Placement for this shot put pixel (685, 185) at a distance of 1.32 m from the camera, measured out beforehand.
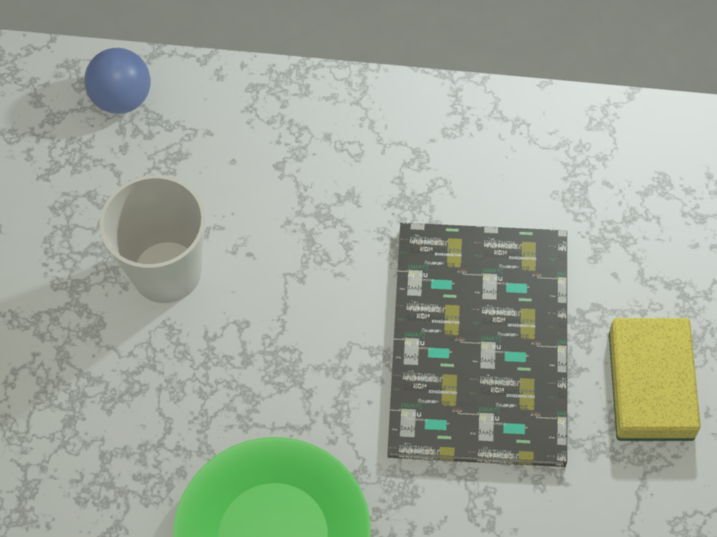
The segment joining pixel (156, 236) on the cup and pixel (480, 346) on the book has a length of 0.28 m.
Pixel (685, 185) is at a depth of 1.32 m.
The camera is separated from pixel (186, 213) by 1.25 m.
